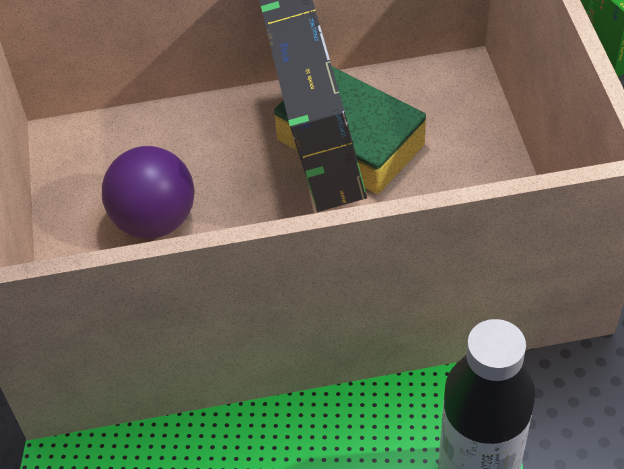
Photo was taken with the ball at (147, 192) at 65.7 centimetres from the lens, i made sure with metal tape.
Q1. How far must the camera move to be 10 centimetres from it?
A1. 55.7 centimetres

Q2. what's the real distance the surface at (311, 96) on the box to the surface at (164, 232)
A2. approximately 12.4 centimetres

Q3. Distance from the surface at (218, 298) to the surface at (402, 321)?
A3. approximately 10.1 centimetres

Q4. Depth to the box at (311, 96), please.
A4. approximately 62.2 centimetres

